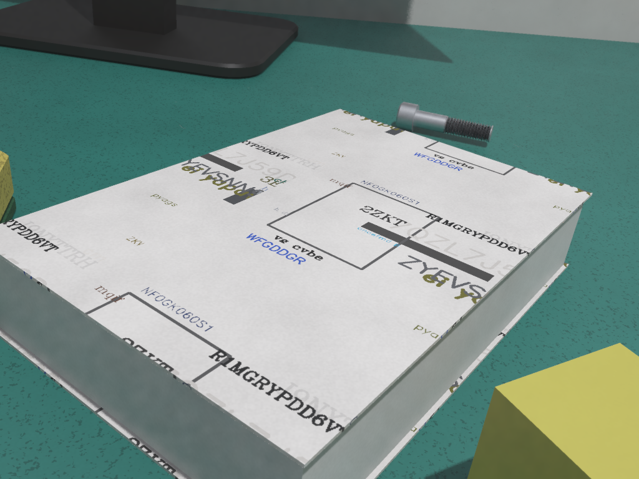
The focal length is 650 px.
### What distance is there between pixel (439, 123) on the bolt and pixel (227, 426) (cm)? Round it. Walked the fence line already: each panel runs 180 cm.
27 cm.

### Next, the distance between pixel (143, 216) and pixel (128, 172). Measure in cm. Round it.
11 cm.

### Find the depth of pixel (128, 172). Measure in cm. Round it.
30 cm.

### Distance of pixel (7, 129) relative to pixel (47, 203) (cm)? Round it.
9 cm.

